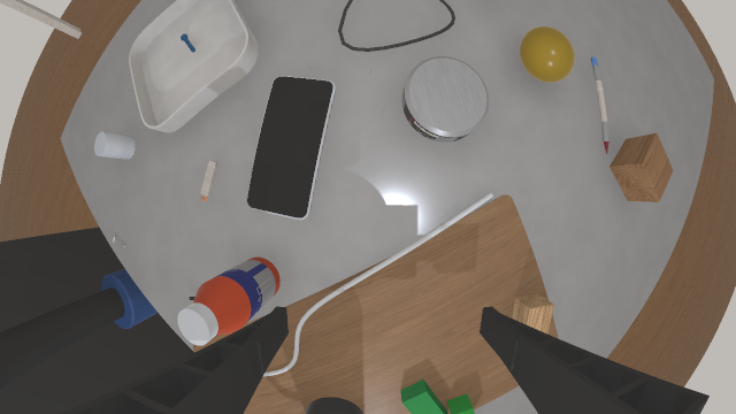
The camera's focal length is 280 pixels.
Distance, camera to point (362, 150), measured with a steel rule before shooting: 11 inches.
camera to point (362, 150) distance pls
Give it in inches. 11 inches
